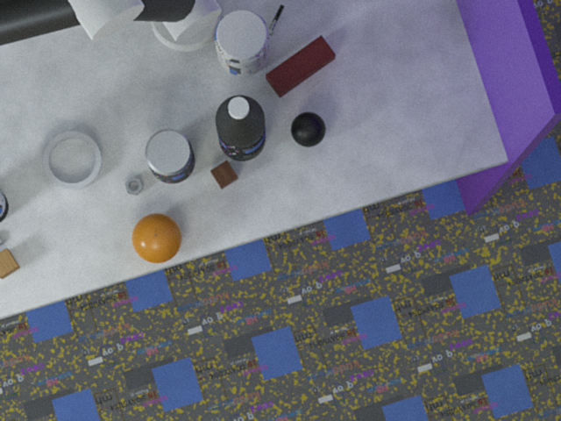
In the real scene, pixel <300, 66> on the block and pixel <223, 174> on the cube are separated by 0.21 m, point to point.
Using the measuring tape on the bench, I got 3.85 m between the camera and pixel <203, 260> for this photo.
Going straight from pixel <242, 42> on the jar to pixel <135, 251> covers 0.37 m.
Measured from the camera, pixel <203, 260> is 3.85 m away.
